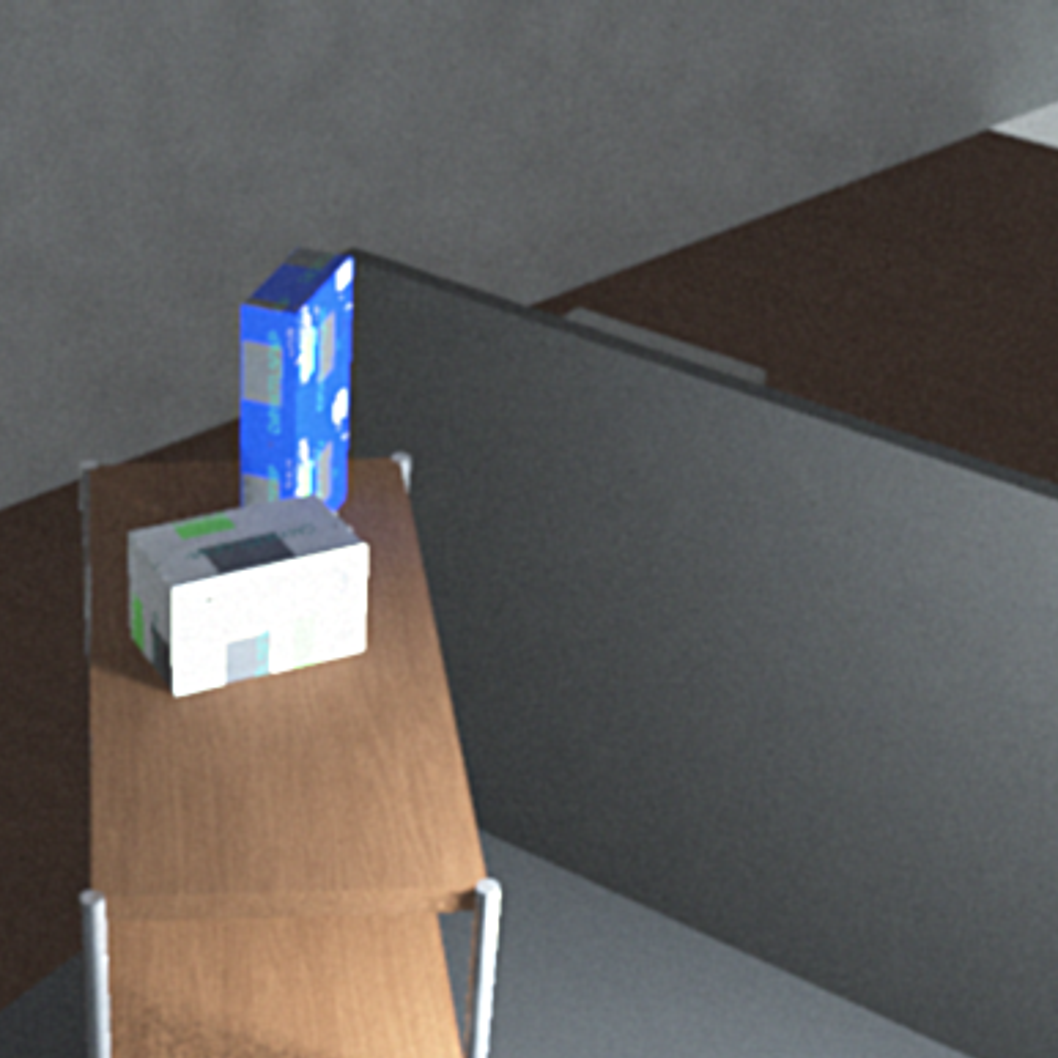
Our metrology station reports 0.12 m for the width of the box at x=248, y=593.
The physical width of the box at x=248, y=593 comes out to 0.12 m.
